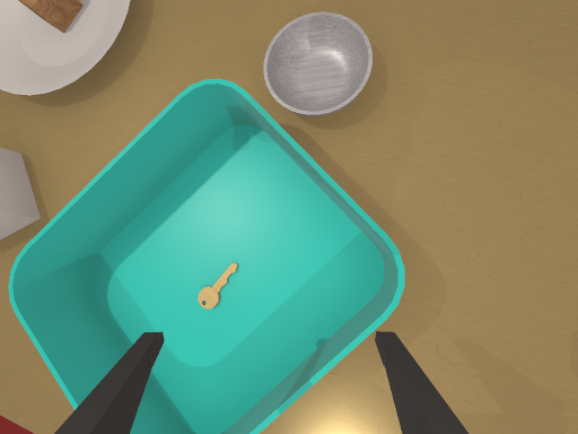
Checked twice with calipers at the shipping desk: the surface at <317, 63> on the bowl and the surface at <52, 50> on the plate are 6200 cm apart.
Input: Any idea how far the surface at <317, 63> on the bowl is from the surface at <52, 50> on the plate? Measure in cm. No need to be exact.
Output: I think there's been a mix-up: it looks like 28 cm, not 6200 cm.
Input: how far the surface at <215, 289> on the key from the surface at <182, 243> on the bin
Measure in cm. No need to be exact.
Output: 5 cm
